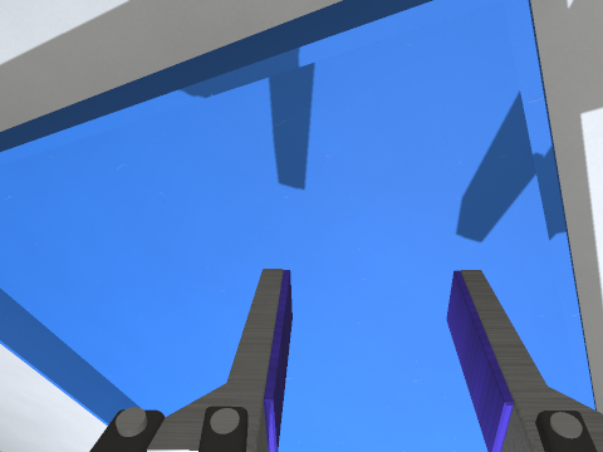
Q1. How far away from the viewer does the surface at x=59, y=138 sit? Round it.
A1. 12 cm.

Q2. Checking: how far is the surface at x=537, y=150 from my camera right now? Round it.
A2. 9 cm.

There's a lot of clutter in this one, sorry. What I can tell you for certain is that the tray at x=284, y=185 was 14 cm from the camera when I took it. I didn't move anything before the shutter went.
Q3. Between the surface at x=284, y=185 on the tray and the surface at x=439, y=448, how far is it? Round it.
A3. 16 cm.

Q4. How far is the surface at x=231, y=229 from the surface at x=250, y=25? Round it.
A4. 7 cm.

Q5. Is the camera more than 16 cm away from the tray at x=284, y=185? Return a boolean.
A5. False

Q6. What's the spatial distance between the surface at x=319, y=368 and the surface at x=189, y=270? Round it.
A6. 7 cm.

